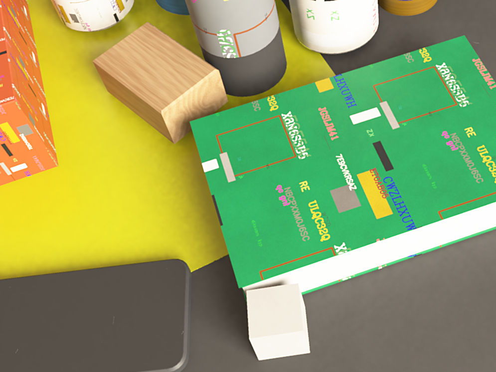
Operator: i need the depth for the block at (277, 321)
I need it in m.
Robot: About 0.407 m
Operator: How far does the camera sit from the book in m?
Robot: About 0.457 m
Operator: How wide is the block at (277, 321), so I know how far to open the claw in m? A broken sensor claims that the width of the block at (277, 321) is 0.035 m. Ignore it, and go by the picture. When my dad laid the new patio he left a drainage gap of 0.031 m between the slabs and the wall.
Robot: About 0.032 m
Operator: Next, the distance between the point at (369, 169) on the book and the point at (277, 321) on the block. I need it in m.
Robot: About 0.114 m
